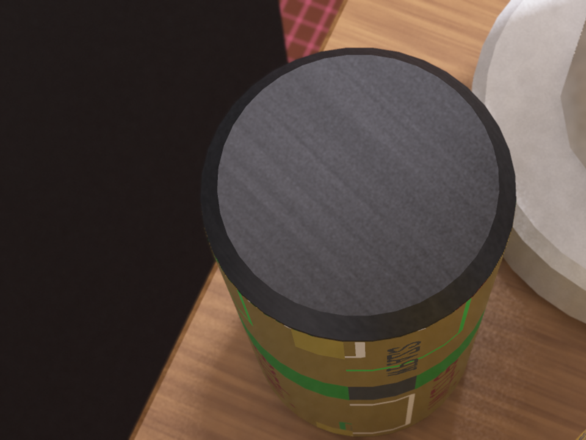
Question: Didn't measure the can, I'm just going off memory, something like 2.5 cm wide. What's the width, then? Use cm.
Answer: 6.4

